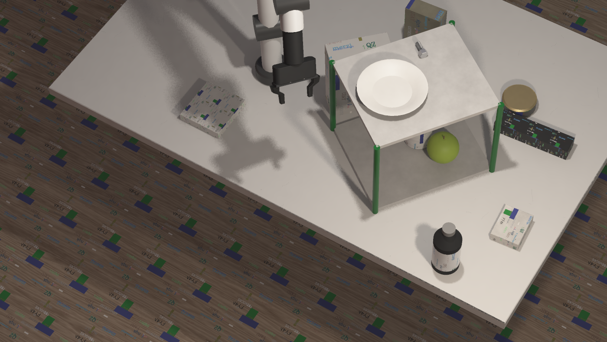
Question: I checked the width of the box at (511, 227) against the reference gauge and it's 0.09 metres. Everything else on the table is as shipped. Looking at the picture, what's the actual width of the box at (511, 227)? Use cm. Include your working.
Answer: Real size = 9.0 cm (as stated)
No estimate is needed, so the answer is 9.0 cm.
